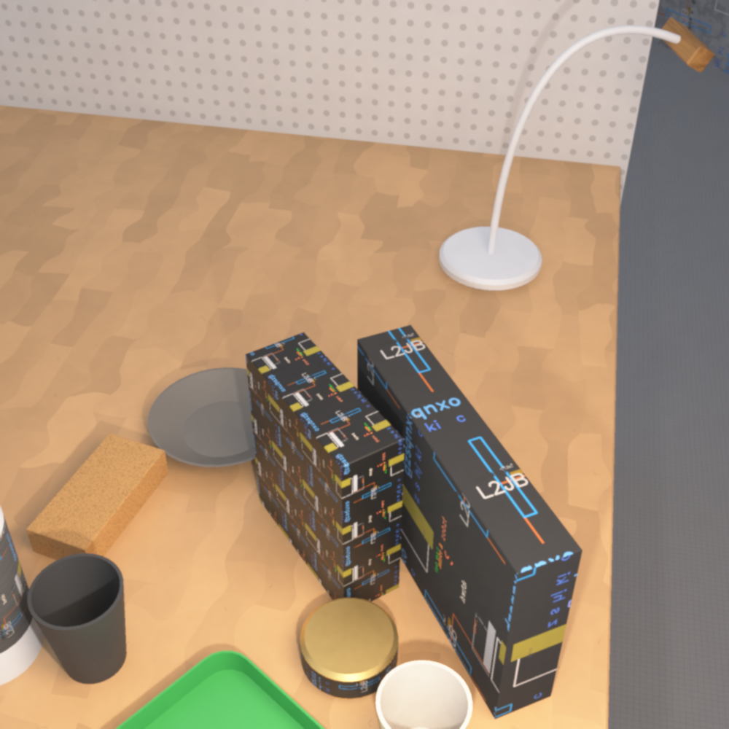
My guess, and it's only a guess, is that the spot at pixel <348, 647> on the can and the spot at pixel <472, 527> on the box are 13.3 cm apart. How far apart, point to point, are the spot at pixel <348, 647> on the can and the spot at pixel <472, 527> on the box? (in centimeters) 17.1 cm
